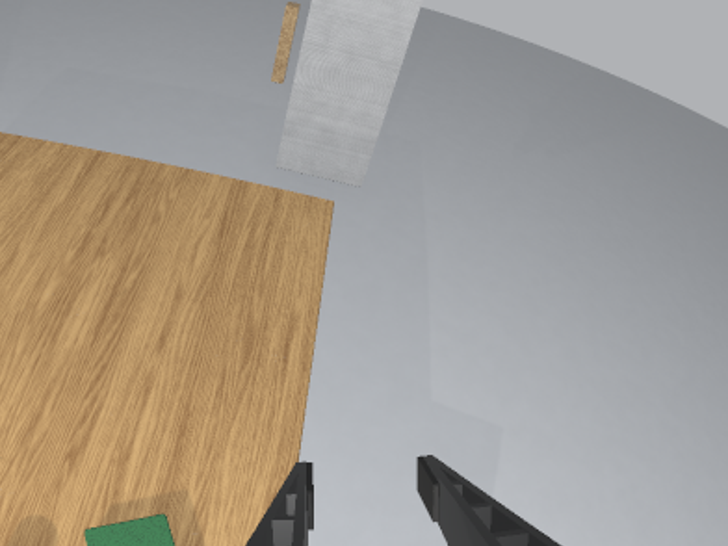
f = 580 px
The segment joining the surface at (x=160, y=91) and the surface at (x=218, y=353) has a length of 2193 mm.
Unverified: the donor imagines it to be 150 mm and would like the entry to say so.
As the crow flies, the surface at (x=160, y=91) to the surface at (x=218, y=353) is 2193 mm.
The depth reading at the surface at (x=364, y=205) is 2136 mm.
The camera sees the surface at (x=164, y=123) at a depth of 2180 mm.
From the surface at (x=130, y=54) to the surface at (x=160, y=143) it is 807 mm.
